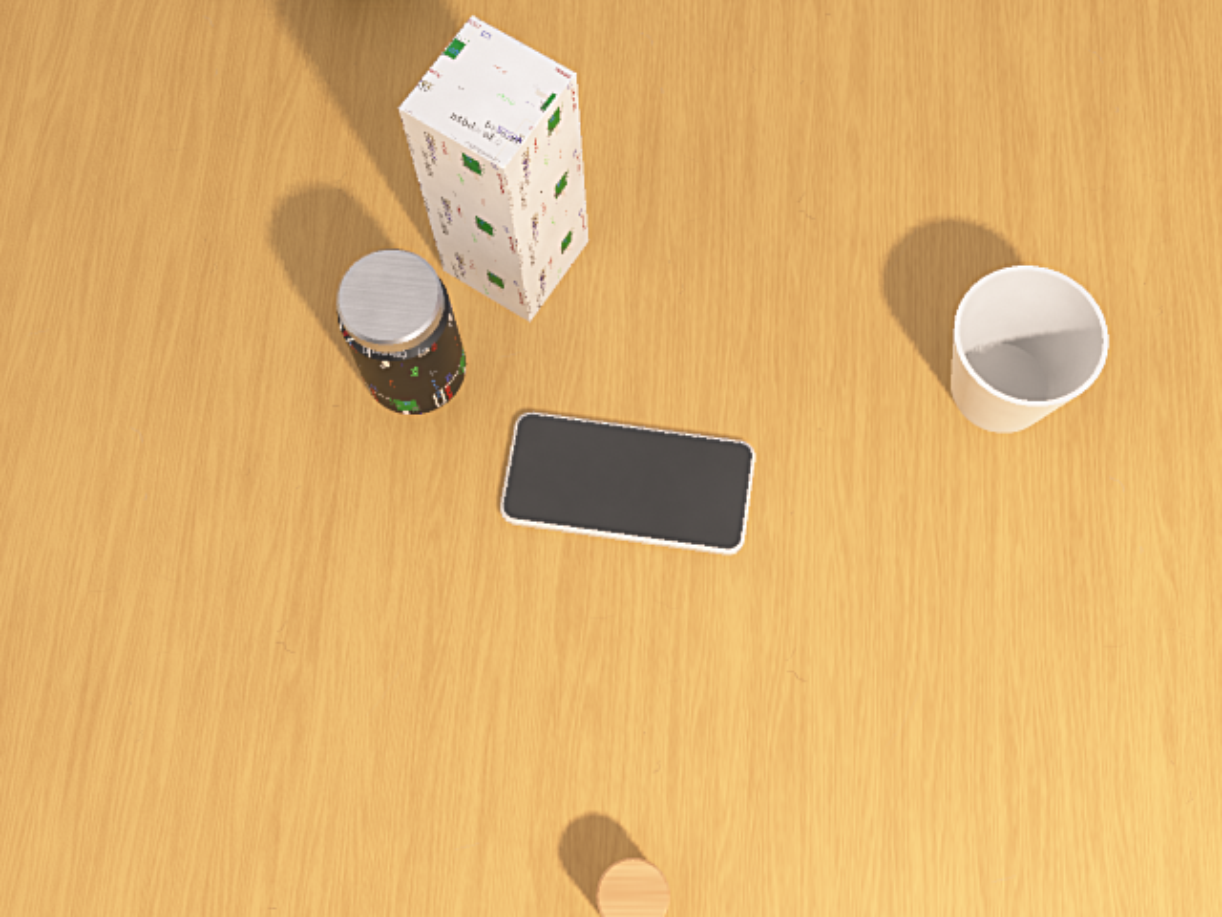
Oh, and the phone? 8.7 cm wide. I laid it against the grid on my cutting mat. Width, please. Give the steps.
Actual size = 8.7 cm (your figure)
Answer: 8.7 cm
